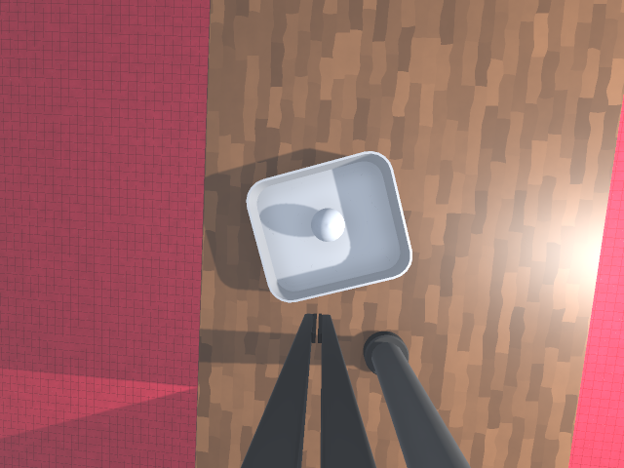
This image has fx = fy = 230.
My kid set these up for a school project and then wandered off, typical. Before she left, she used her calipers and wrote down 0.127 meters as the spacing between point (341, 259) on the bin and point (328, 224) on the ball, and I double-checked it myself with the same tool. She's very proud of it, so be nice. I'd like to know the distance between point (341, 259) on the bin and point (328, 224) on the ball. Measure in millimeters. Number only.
127
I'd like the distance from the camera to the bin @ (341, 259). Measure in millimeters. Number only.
593
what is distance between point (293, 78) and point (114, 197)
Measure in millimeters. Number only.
1866
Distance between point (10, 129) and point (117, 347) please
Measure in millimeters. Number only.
1845
